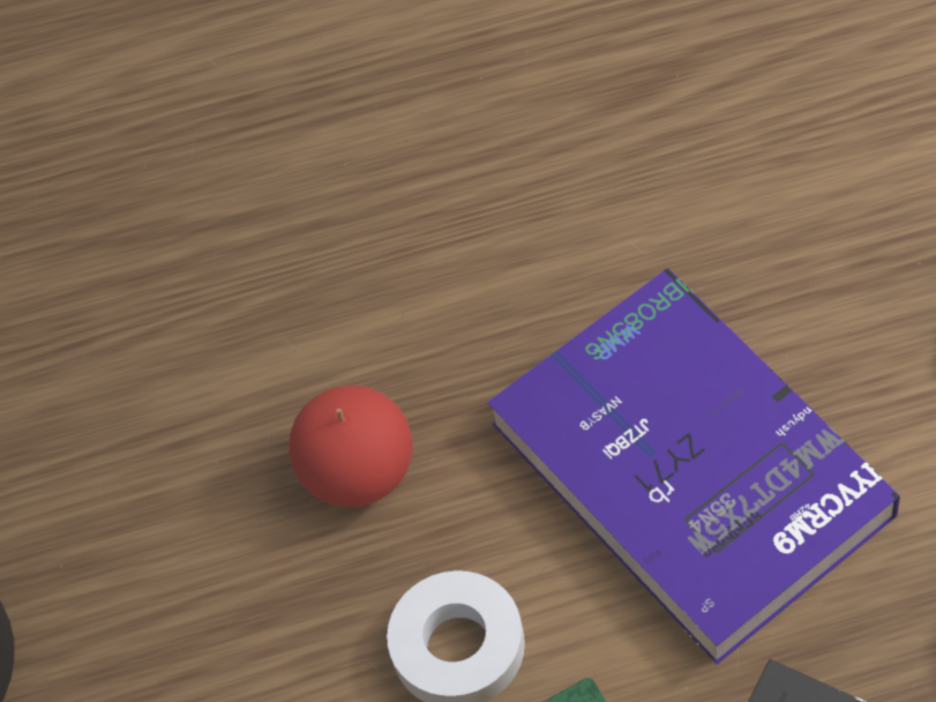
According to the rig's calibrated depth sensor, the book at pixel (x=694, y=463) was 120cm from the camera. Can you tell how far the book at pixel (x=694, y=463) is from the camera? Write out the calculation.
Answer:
Distance ≈ 120.0 cm (your figure)
No estimate is needed, so the answer is 120.0 cm.
